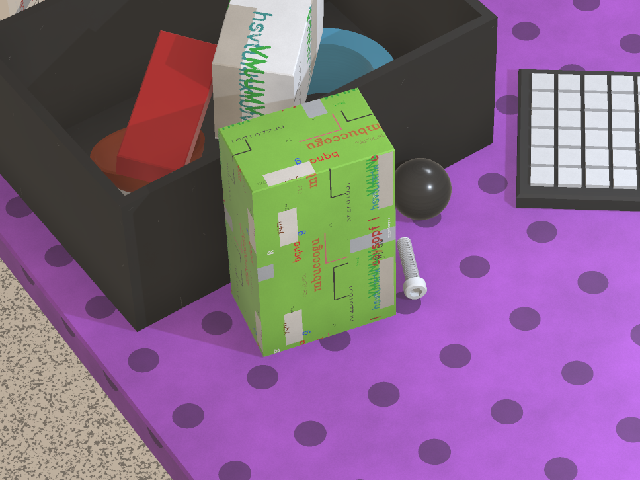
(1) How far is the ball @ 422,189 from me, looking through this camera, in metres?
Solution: Roughly 1.59 meters.
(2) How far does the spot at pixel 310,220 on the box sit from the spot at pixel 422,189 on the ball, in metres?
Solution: Roughly 0.15 meters.
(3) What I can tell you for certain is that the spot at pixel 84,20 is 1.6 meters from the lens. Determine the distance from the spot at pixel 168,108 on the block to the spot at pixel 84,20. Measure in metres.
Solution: Roughly 0.12 meters.
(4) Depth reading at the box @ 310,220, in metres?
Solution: Roughly 1.44 meters.
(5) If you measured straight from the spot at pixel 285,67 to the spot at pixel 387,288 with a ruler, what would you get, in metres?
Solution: Roughly 0.16 meters.
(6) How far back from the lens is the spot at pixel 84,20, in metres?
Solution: 1.6 meters.
